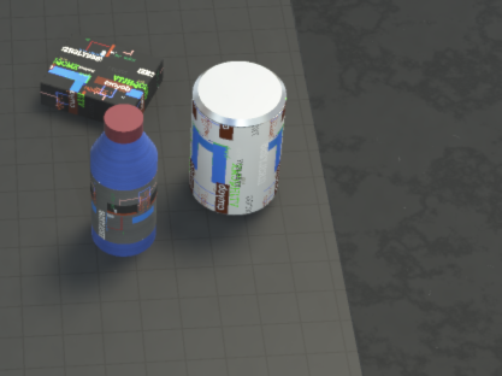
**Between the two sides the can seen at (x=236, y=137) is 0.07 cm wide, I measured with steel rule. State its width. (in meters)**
0.07 cm can't be right. It looks like about 0.07m.

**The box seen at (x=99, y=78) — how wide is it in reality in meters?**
Roughly 0.09m

